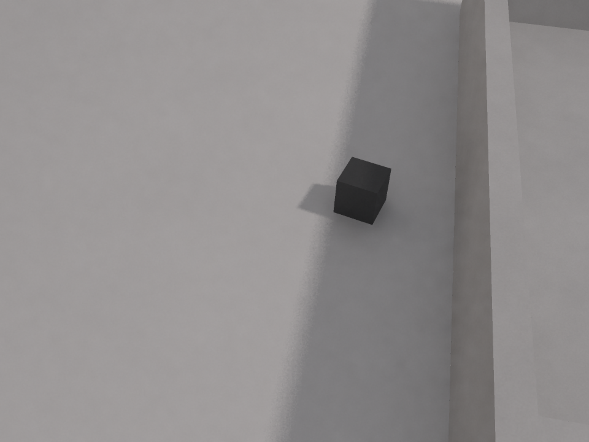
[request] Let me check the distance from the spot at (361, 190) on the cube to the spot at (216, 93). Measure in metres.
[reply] 0.137 meters
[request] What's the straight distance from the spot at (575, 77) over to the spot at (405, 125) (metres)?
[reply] 0.127 meters
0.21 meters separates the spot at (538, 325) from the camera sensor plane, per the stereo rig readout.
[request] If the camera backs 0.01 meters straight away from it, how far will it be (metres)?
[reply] 0.22 meters
